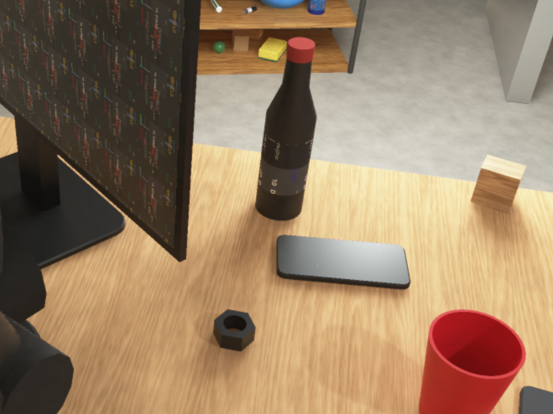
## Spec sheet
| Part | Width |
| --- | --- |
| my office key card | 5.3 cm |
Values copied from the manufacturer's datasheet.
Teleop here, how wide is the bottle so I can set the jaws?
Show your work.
Depth ≈ 97.7 cm
Edge pixels: (264, 125), (314, 132)
Apparent span = √((314 − 264)² + (132 − 125)²) = 50 px
Focal length ≈ 830 px
Physical span = depth × apparent span ÷ focal length = 97.7 × 50 ÷ 830 = 5.9 cm
